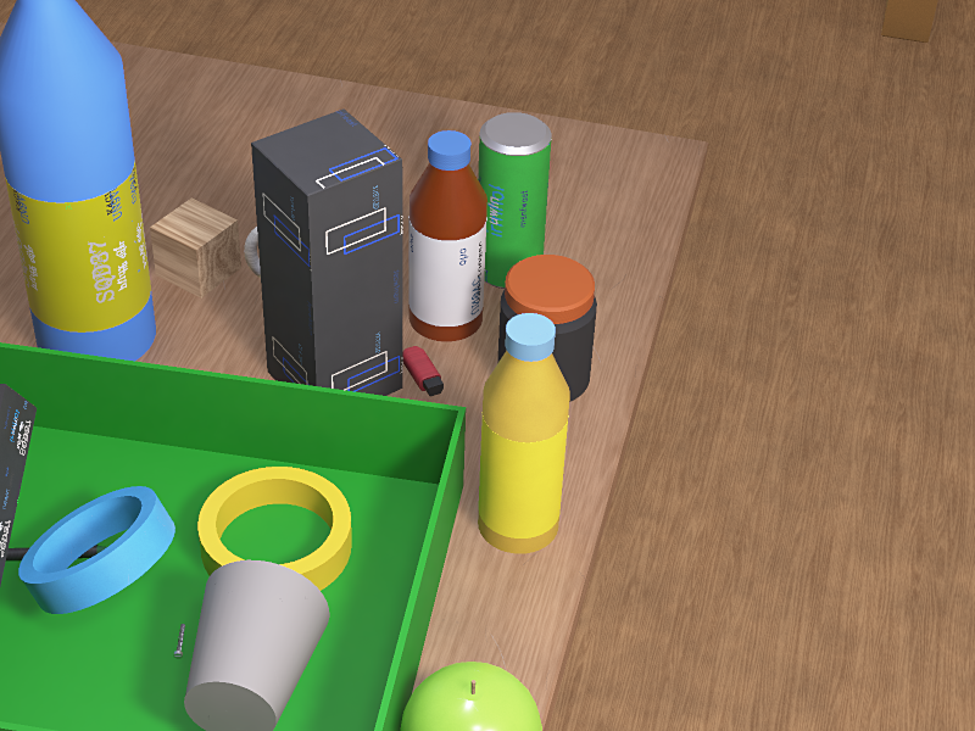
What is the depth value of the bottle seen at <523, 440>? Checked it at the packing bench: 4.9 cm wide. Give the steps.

Physical span ≈ 4.9 cm, as given
Edges: (482, 430), (566, 436)
Span in the image = √((566 − 482)² + (436 − 430)²) = 84 px
Focal length ≈ 1750 px
Depth = focal length × physical span / span in the image = 1750 × 4.9 / 84 = 102.1 cm
